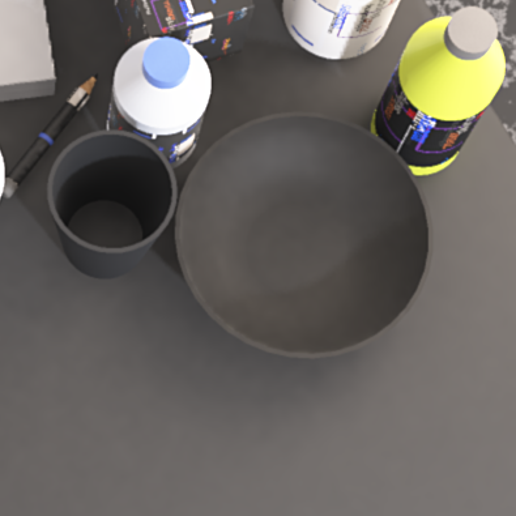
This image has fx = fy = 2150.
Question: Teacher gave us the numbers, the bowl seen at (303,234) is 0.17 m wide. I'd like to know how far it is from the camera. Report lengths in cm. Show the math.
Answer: Real size = 17.0 cm, as given
Edges: (175, 234), (433, 234)
Apparent size = 433 - 175 = 258 px
Depth = focal length * real size / apparent size = 2150 * 17.0 / 258 = 141.7 cm
